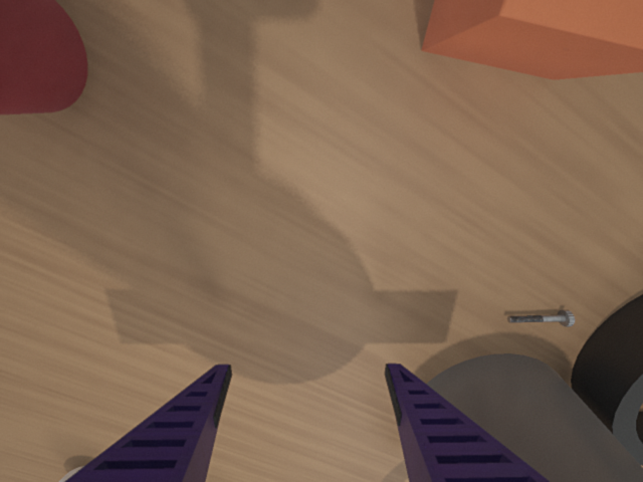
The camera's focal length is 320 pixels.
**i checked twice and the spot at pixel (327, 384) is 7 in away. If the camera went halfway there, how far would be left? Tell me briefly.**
That would be 3.5 in.

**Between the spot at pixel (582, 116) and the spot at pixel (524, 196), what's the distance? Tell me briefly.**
1.4 in

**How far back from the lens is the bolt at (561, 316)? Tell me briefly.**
6.2 in.

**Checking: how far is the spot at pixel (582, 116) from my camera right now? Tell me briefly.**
That's 4.9 in.

